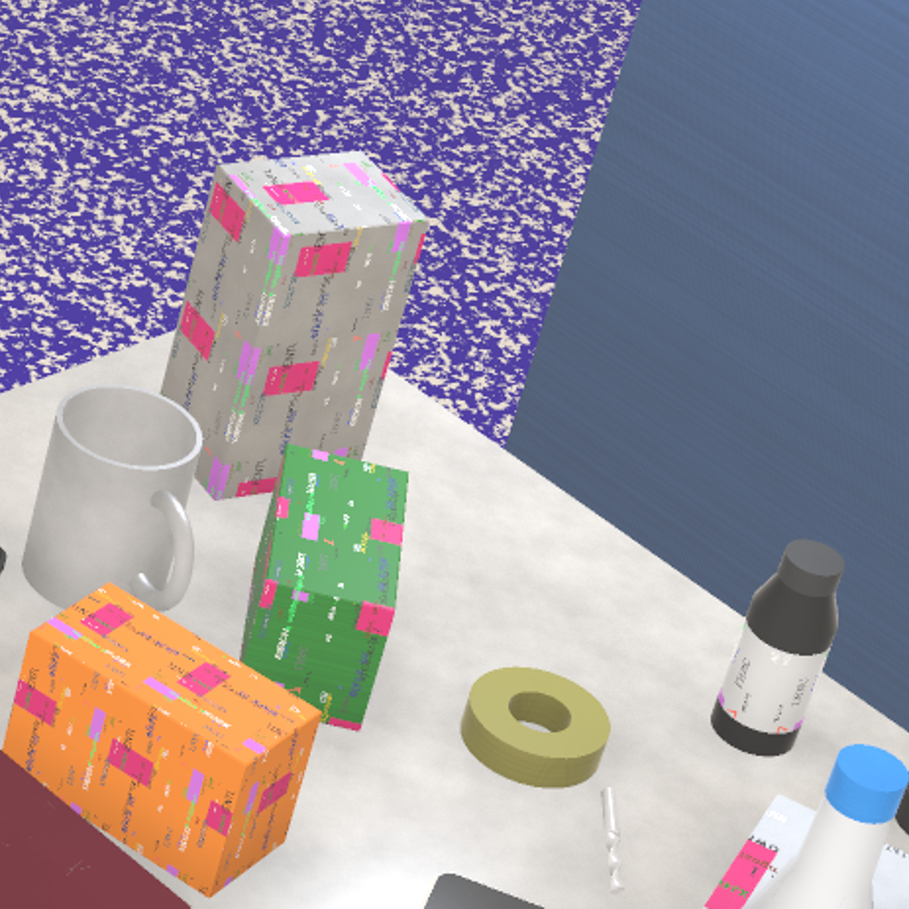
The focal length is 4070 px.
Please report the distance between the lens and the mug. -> ~1.98 metres
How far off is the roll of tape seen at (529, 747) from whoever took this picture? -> ~1.97 metres
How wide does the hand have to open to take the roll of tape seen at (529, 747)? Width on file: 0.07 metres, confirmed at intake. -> 0.07 metres
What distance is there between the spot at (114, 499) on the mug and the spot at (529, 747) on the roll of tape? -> ~0.23 metres
